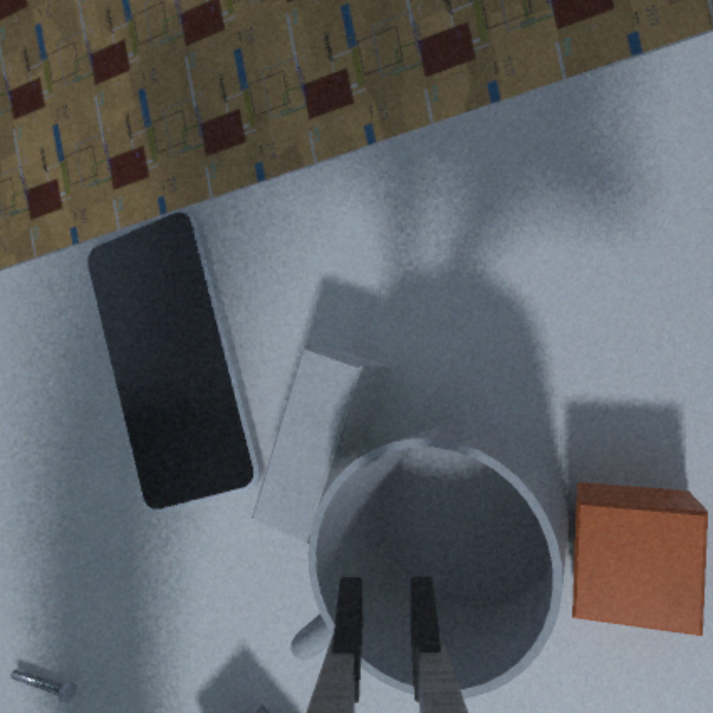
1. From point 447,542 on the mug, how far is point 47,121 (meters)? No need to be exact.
1.26 metres
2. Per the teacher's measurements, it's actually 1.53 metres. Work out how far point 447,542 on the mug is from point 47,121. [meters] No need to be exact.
1.53 metres
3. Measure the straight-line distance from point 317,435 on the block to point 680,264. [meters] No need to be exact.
0.21 metres
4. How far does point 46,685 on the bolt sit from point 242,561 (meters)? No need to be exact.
0.18 metres
